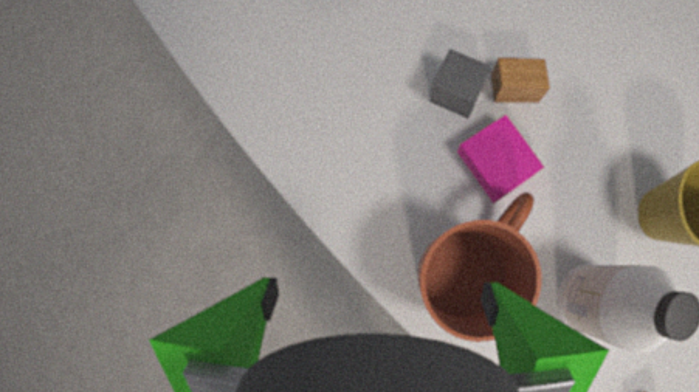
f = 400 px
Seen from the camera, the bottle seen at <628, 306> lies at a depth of 197 mm.
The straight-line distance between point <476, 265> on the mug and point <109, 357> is 1383 mm.
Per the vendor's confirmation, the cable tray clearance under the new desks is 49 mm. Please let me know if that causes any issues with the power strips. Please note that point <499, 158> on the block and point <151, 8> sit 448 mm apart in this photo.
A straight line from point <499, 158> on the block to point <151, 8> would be 448 mm long.
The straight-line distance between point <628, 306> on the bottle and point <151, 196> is 1318 mm.
